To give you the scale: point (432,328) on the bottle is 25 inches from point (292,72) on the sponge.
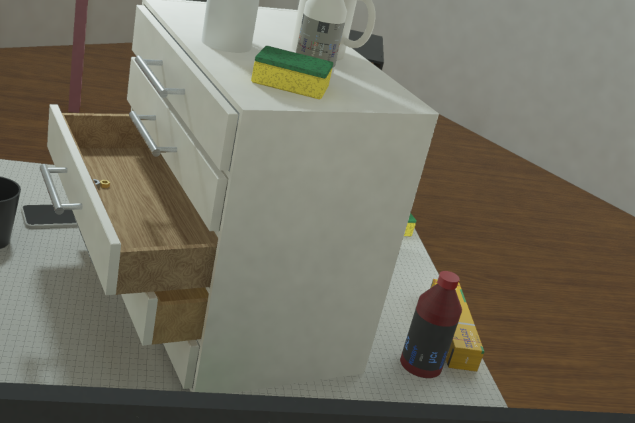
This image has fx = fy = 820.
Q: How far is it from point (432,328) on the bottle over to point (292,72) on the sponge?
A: 25 inches
